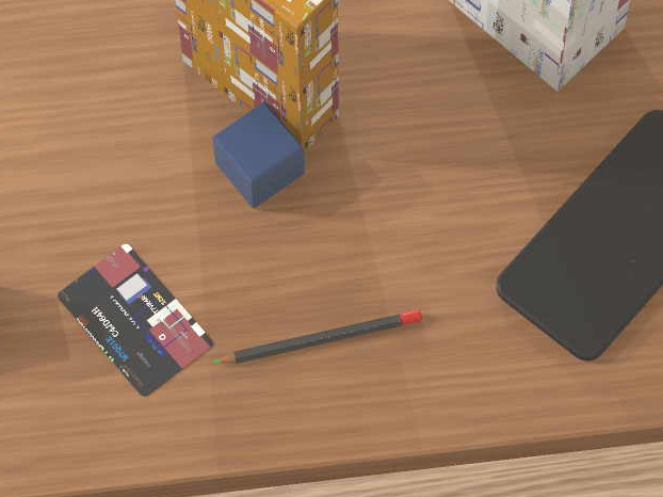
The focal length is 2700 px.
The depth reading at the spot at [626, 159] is 1.64 m.
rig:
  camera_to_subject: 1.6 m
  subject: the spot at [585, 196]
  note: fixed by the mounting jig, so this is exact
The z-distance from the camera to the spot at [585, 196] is 1.6 m.
